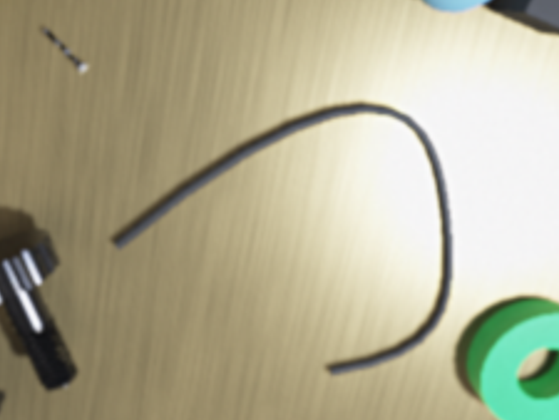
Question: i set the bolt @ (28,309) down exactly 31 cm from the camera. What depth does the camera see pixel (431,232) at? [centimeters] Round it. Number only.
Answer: 36

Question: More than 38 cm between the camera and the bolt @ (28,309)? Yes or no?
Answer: No

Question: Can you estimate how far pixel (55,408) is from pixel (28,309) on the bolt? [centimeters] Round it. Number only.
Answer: 8

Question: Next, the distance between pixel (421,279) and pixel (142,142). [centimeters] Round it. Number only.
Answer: 16

